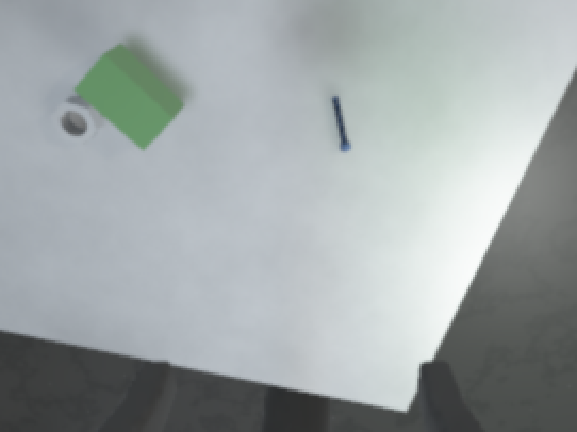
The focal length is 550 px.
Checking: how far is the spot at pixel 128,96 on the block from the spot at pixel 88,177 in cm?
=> My estimate is 8.9cm.
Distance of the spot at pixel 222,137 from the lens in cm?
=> 38.6cm.
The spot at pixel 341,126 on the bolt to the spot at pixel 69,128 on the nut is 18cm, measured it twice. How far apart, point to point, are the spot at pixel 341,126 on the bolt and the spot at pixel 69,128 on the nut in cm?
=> It comes to 18cm.
